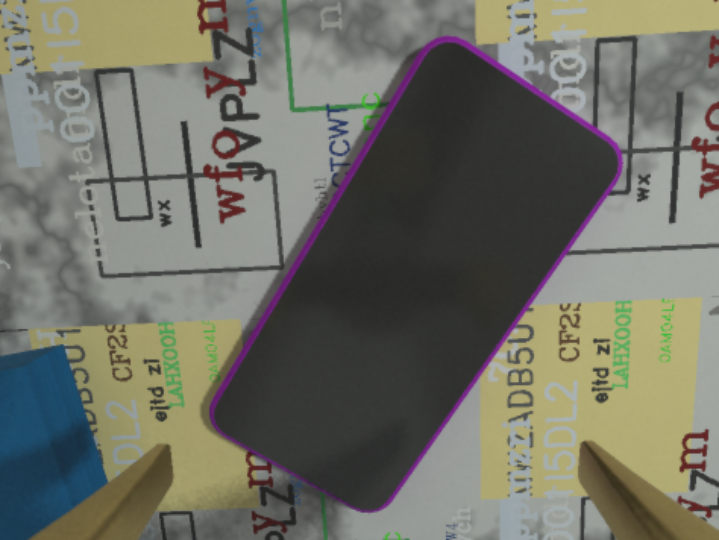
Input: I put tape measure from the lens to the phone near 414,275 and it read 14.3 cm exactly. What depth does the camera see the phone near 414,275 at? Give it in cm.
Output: 14.3 cm
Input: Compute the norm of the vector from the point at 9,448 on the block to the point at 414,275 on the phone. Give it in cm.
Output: 11.4 cm
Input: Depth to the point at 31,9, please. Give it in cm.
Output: 14.1 cm
